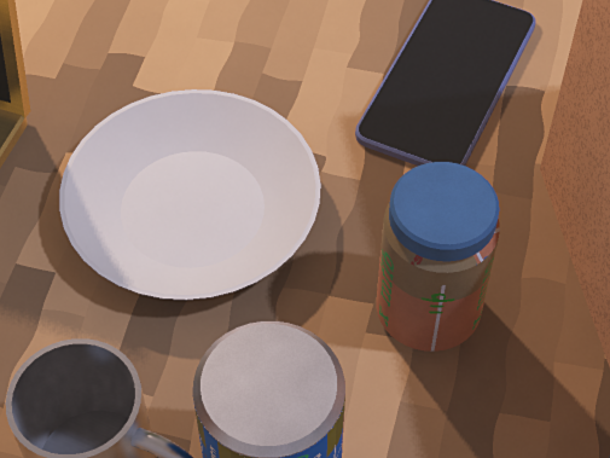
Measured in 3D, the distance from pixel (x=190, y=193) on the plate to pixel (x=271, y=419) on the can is 243 millimeters.
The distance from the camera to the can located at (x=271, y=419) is 583 millimeters.
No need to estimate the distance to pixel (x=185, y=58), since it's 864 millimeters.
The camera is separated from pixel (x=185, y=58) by 864 millimeters.
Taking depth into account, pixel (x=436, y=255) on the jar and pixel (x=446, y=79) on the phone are 229 millimeters apart.
